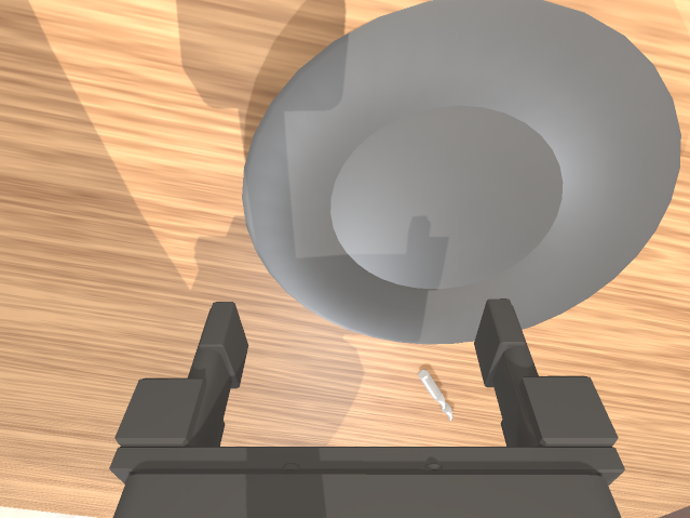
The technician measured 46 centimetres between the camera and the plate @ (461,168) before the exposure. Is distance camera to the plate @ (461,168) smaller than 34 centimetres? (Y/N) N.
